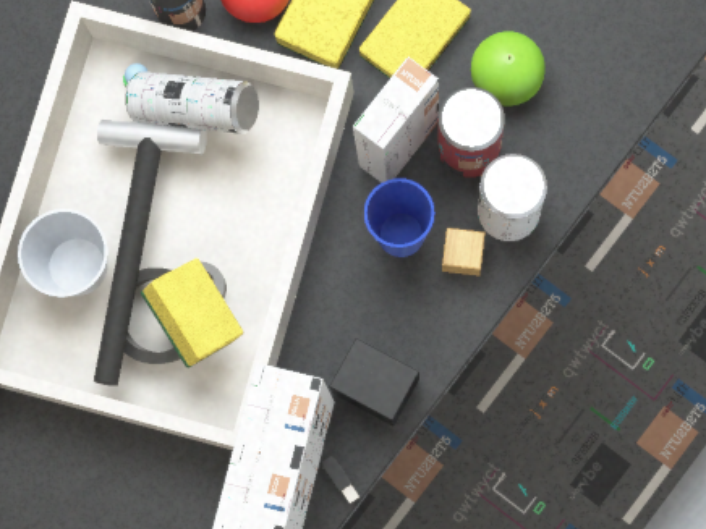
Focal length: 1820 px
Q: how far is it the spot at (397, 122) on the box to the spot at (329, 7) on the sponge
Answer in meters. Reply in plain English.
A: I'd say 0.22 meters.
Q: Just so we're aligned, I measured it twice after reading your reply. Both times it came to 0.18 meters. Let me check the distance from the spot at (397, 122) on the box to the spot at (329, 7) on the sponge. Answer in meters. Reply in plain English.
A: According to the information above, 0.18 meters.
